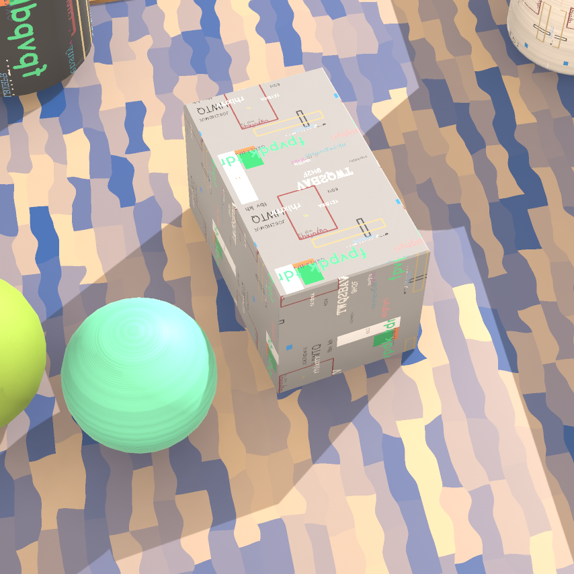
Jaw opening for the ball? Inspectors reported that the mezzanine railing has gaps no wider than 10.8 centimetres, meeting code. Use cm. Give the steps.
Distance from the camera ~ 60.3 cm
Endpoints: (69, 410), (208, 340)
Apparent span = sqrt((208 - 69)**2 + (410 - 340)**2) = 156 px
Focal length ~ 1430 px
Real span = distance from the camera * apparent span / focal length = 60.3 * 156 / 1430 = 6.6 cm
